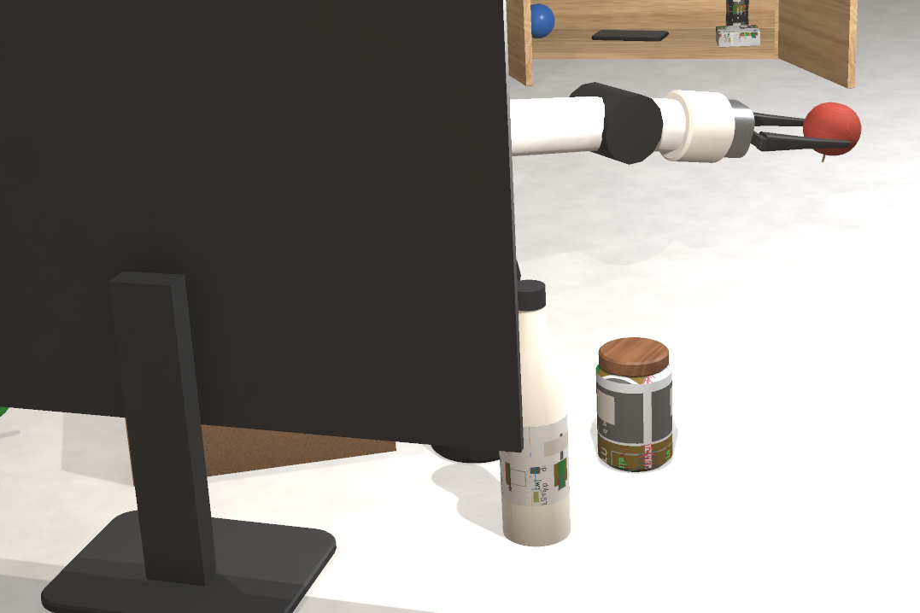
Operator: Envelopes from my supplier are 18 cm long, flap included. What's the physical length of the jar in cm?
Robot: 13 cm
